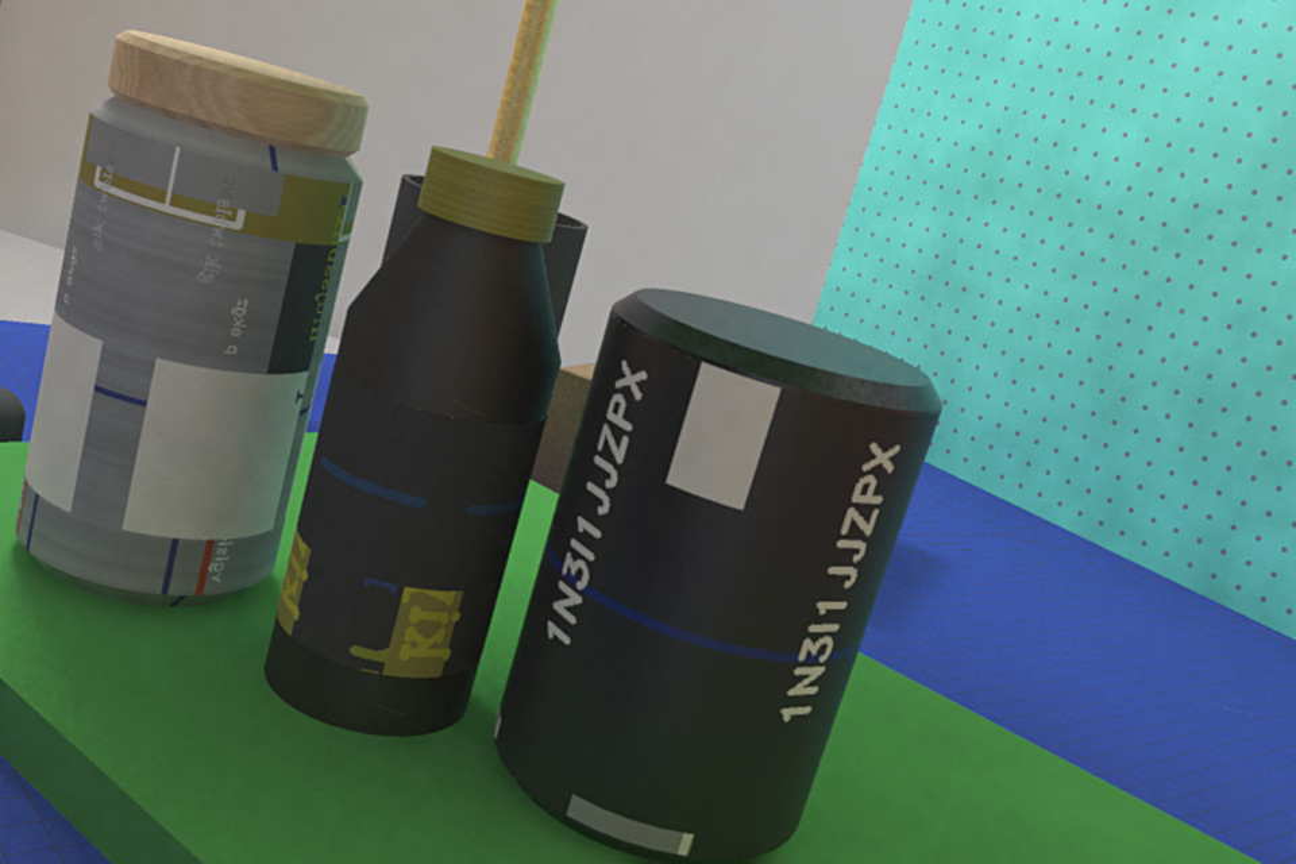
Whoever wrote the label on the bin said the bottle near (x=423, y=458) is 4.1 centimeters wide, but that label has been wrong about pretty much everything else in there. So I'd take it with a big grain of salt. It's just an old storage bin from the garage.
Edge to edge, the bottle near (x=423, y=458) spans 4.7 centimeters.
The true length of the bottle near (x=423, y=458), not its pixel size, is 12.9 centimeters.
